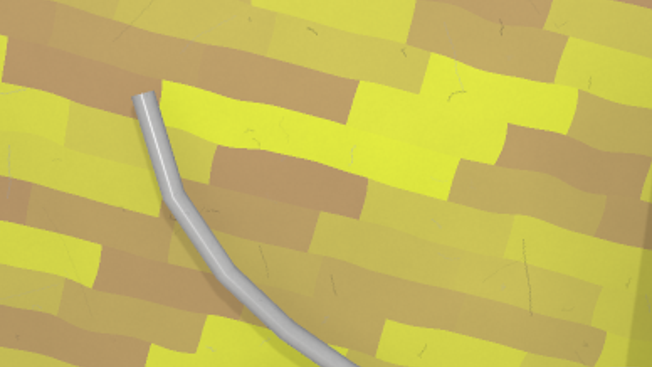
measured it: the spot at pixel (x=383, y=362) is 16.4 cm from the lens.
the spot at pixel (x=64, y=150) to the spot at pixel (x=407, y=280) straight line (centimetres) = 8.9
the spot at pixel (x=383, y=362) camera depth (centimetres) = 16.4
